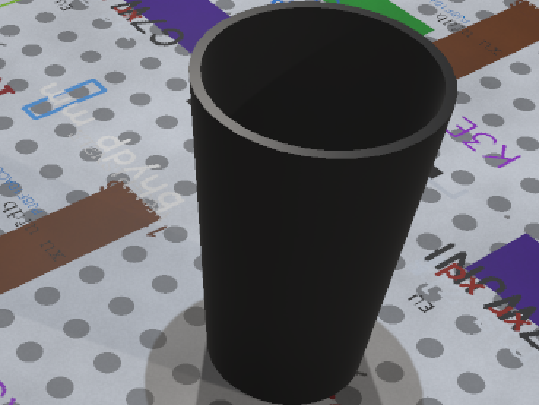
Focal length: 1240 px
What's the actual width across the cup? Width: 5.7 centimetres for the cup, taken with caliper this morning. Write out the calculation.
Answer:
Actual size = 5.7 cm (your figure)
There's nothing to calculate: the width is 5.7 cm.
